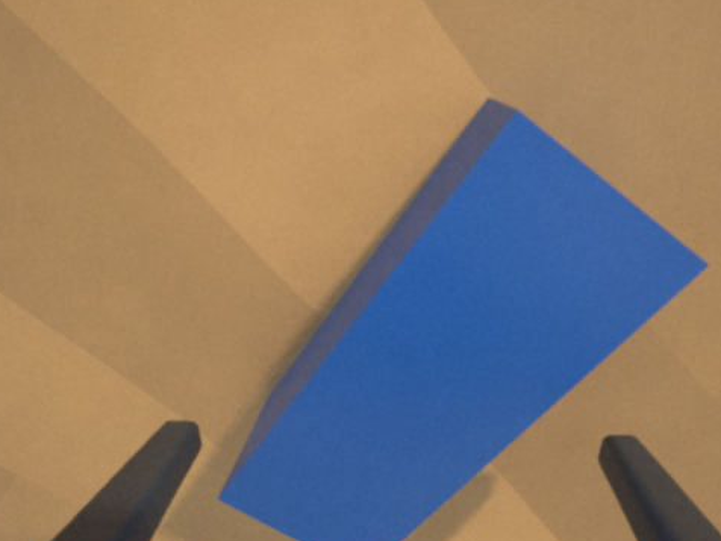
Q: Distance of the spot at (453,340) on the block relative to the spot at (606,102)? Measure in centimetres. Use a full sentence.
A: In the real scene, the spot at (453,340) on the block and the spot at (606,102) are separated by 5.5 centimetres, point to point.
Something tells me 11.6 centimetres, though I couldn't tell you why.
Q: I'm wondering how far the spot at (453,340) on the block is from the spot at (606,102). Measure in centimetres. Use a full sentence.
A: In the real scene, the spot at (453,340) on the block and the spot at (606,102) are separated by 5.5 centimetres, point to point.
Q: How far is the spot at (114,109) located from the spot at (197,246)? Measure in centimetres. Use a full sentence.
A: The distance from the spot at (114,109) to the spot at (197,246) is 3.1 centimetres.
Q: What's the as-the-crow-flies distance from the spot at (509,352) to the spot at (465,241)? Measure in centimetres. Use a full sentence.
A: From the spot at (509,352) to the spot at (465,241) it is 2 centimetres.
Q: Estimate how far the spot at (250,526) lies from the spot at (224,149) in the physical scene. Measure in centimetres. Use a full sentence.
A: Measured point to point, the spot at (224,149) and the spot at (250,526) are 11.2 centimetres apart.
